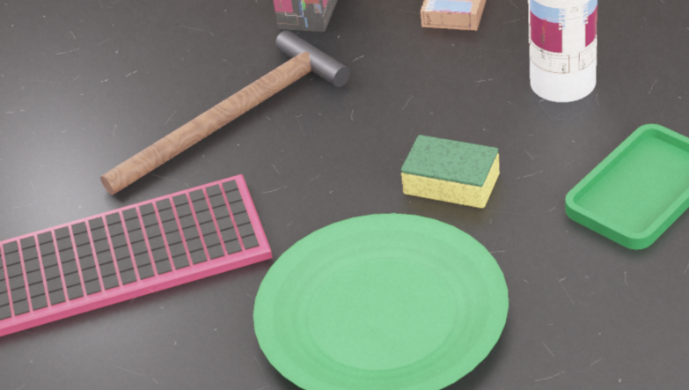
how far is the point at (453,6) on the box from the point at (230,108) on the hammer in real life About 0.31 m.
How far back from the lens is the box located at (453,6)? About 1.76 m.
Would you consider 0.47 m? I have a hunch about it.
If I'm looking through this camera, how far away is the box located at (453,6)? About 1.76 m.
